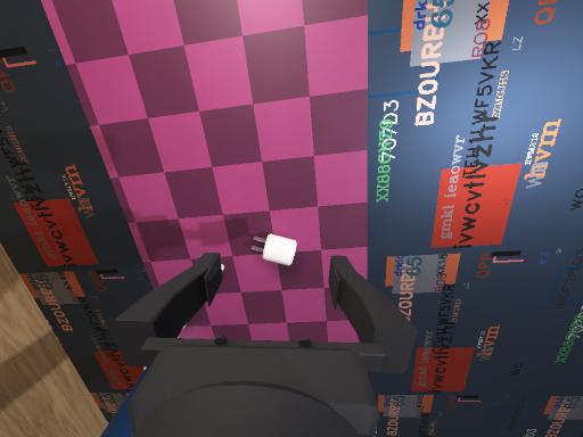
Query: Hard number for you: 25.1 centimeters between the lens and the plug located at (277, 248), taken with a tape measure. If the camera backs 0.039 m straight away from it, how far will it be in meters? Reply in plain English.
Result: That comes to 0.29 m.
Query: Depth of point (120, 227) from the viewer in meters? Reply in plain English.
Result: The camera is 0.287 m from point (120, 227).
